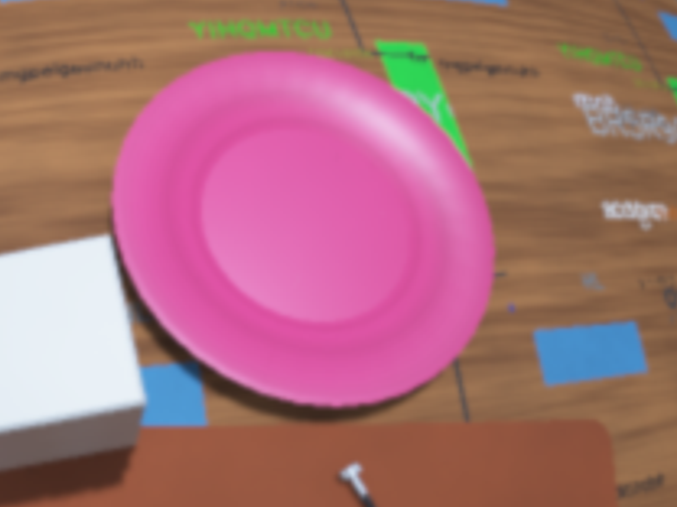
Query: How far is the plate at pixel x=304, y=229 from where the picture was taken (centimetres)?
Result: 24.7 cm
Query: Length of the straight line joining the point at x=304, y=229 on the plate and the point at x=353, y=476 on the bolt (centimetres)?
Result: 8.8 cm
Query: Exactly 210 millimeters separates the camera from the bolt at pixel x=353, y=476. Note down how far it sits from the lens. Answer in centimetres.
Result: 21 cm
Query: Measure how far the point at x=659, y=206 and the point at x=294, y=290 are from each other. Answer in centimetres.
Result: 20.1 cm
